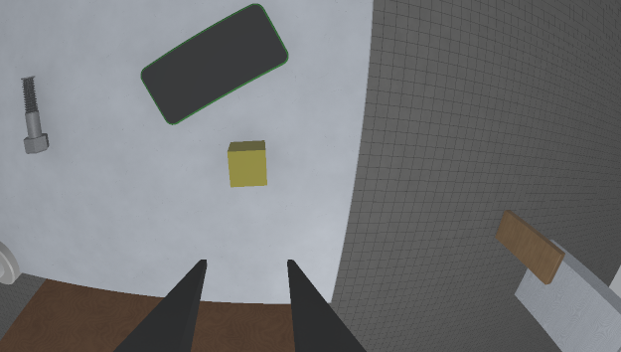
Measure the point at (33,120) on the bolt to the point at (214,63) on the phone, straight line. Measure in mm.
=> 237 millimeters
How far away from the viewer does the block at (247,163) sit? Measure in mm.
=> 304 millimeters
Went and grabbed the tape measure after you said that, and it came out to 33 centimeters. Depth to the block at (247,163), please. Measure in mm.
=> 330 millimeters
